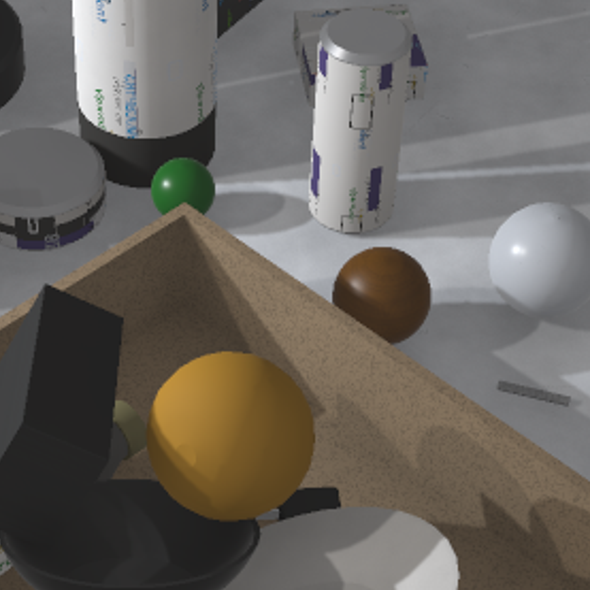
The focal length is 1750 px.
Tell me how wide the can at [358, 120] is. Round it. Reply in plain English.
It's about 5 centimeters across.
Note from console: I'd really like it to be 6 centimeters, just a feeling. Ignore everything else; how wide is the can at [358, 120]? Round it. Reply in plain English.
About 5 centimeters.
